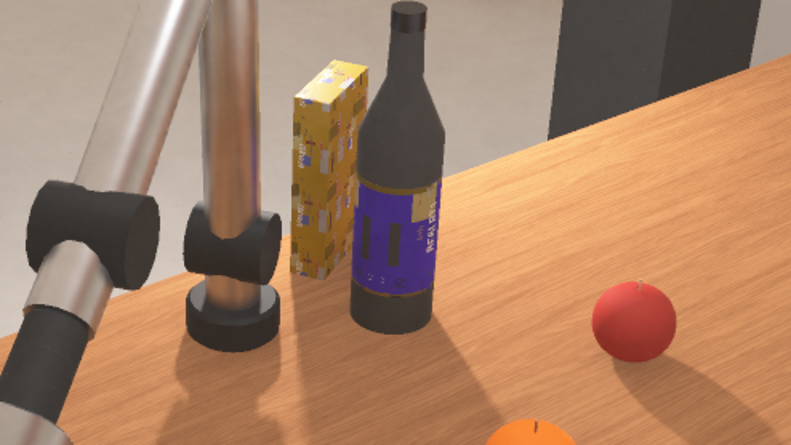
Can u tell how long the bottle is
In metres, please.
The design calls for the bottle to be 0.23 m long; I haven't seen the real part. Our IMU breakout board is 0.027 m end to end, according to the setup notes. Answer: 0.31 m.
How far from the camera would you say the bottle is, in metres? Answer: 1.35 m.
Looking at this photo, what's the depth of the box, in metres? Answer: 1.44 m.
